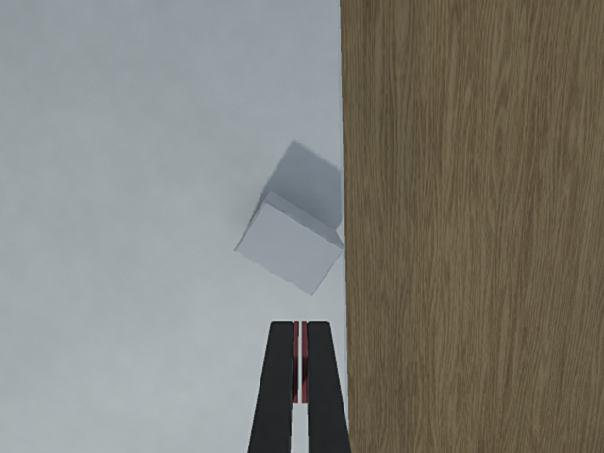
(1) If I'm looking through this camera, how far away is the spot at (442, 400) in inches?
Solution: About 45.2 inches.
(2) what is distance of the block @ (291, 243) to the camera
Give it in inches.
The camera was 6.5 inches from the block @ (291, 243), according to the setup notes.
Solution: 6.5 inches.
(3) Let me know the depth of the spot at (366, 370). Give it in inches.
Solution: About 44.2 inches.
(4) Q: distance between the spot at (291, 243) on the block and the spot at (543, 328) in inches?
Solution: About 50 inches.
